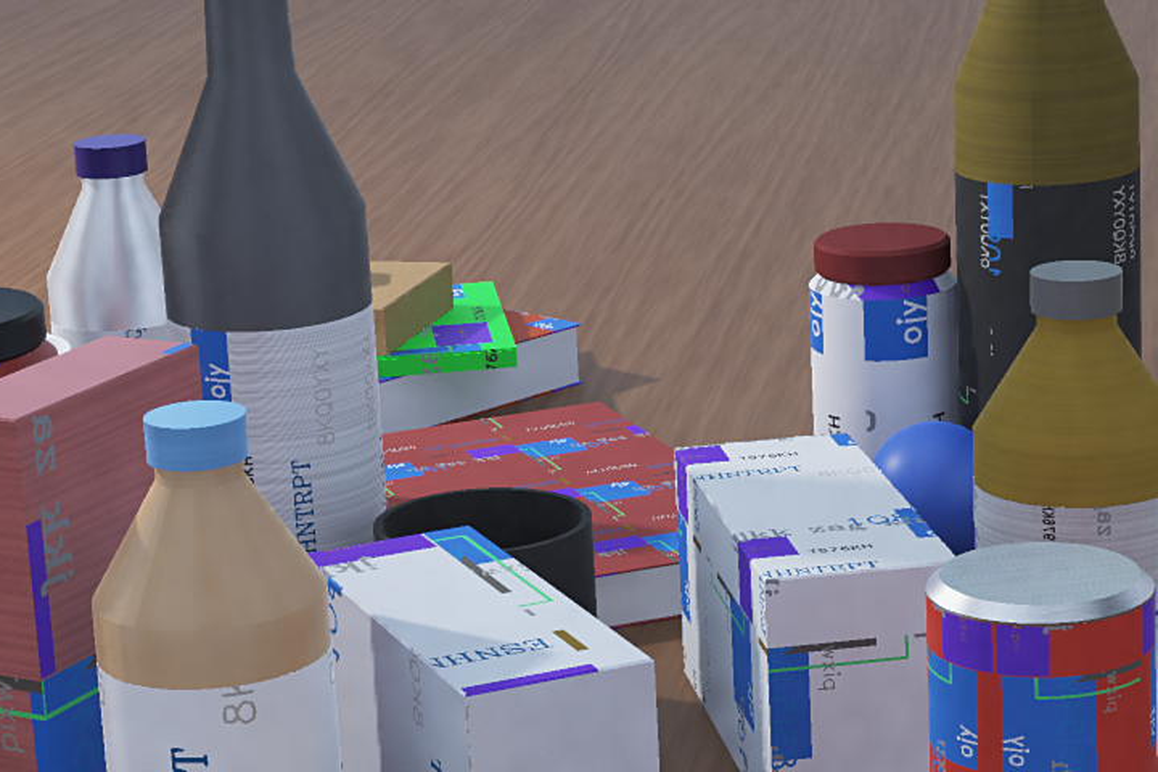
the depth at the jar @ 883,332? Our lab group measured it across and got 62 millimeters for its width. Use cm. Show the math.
Actual span = 6.2 cm, as given
Opposite edges: (811, 343), (957, 338)
Span in the image = sqrt((957 - 811)^2 + (343 - 338)^2) = 146 px
Focal length ≈ 3340 px
Depth = focal length * actual span / span in the image = 3340 * 6.2 / 146 = 141.8 cm
